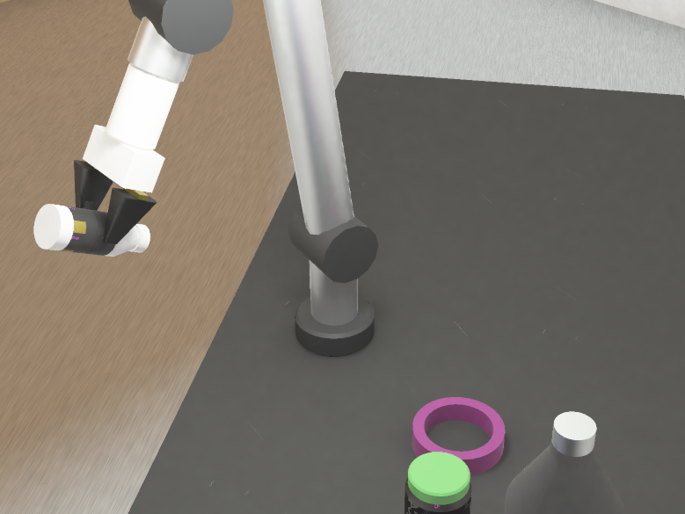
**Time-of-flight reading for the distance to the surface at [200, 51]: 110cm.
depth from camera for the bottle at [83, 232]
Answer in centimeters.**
112.6

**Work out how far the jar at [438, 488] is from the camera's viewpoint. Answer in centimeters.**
105.3

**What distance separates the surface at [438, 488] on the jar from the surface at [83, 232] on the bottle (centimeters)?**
43.9

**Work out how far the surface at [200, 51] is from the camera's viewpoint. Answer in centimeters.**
110

